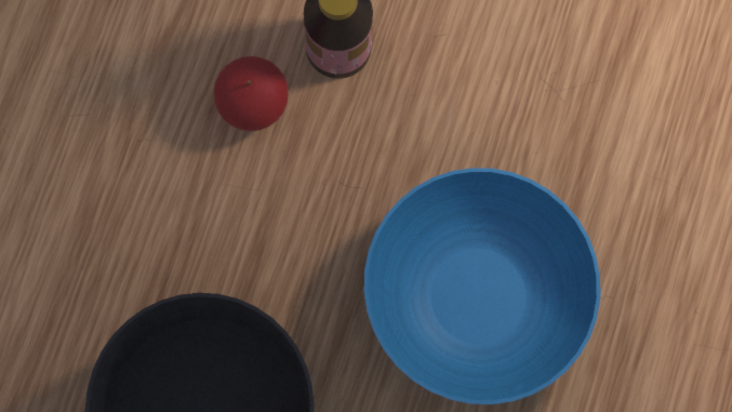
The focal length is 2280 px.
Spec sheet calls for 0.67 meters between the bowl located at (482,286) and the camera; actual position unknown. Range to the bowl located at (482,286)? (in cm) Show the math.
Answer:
Physical size ≈ 18.1 cm
Opposite edges: (364, 286), (599, 286)
Size in the image = 599 − 364 = 235 px
Depth = focal length × physical size / size in the image = 2280 × 18.1 / 235 = 175.6 cm
